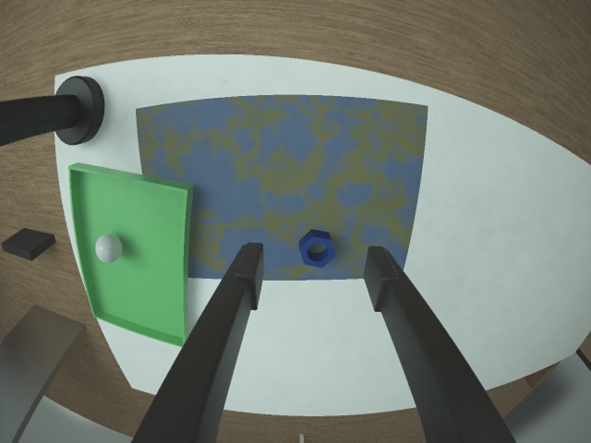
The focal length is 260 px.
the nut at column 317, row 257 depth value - 31.8 centimetres
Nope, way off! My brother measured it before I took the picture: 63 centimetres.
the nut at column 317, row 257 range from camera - 63 centimetres
